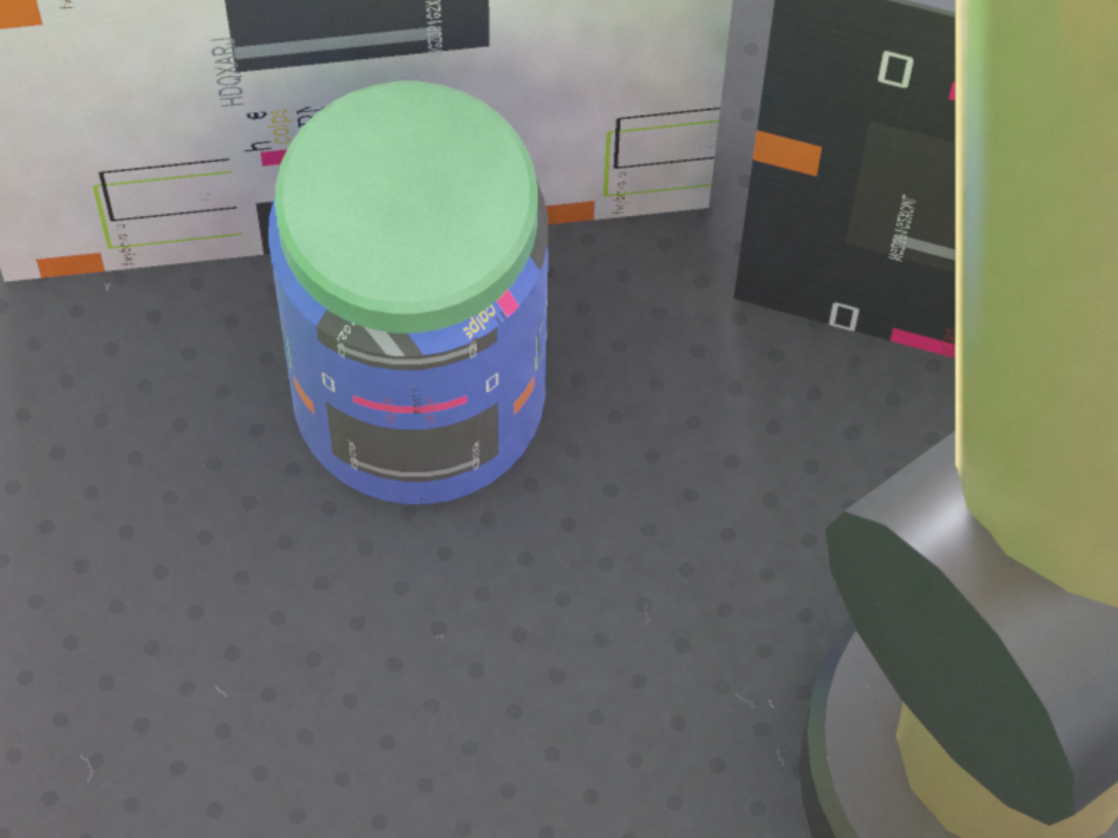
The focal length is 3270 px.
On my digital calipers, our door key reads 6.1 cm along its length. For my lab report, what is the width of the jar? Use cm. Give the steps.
Distance ~ 81.4 cm
Edge pixels: (277, 292), (546, 292)
Size in the image = 546 - 277 = 269 px
Physical size = distance * size in the image / focal length = 81.4 * 269 / 3270 = 6.7 cm
